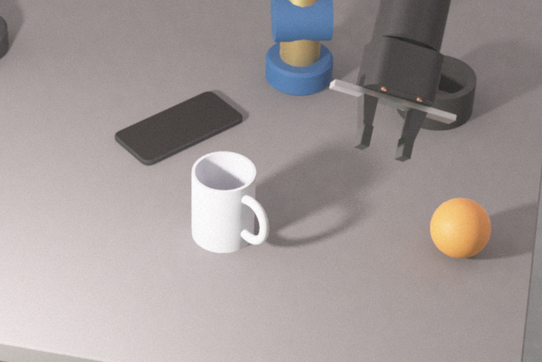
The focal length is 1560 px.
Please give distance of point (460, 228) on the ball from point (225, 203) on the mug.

0.26 m.

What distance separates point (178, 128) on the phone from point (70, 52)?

0.22 m.

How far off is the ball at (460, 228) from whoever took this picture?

1.71 m.

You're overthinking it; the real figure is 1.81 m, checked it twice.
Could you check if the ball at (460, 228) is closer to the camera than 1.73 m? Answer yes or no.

No.

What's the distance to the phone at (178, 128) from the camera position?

2.02 m.

